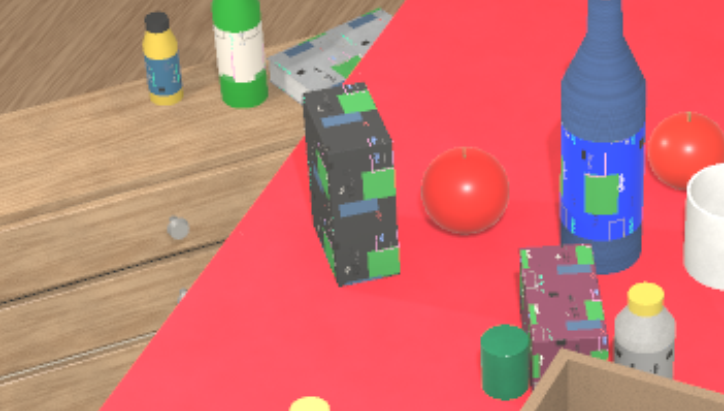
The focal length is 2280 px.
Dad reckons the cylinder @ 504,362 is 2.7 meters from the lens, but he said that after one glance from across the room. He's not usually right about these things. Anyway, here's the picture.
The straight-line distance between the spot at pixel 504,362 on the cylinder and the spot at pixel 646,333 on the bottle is 0.13 meters.
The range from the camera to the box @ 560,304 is 1.95 meters.
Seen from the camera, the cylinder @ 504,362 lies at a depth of 1.94 meters.
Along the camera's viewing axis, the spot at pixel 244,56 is 2.89 meters out.
